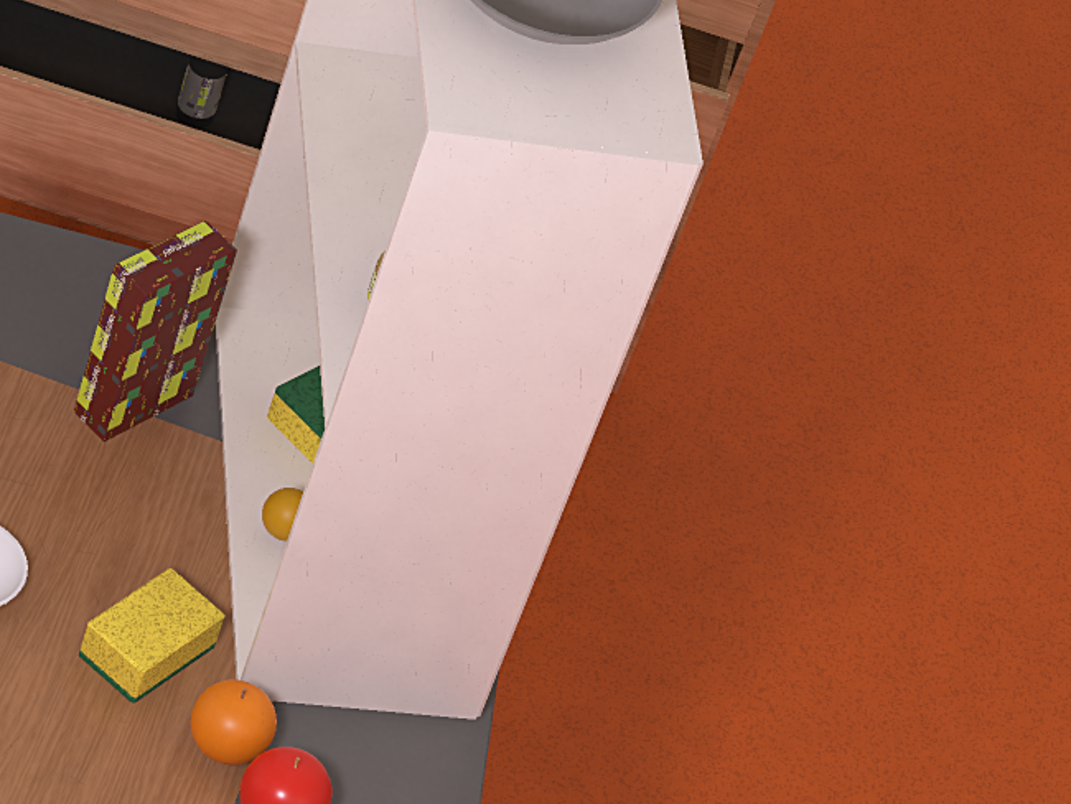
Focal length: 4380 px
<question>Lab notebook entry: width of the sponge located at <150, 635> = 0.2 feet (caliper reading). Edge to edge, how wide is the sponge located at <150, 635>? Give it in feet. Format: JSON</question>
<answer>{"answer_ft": 0.2}</answer>
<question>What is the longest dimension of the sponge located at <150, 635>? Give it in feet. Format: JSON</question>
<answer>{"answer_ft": 0.3}</answer>
